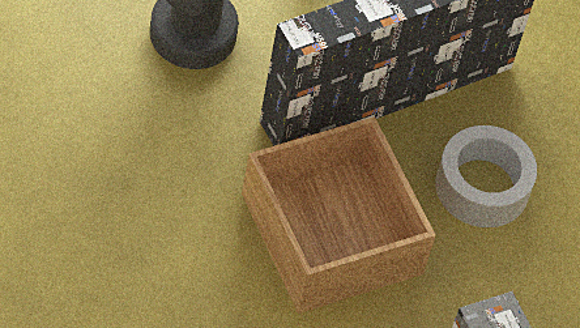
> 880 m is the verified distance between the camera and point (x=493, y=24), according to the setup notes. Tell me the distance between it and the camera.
Roughly 2.8 m. The 880 m figure must have the wrong number or unit.
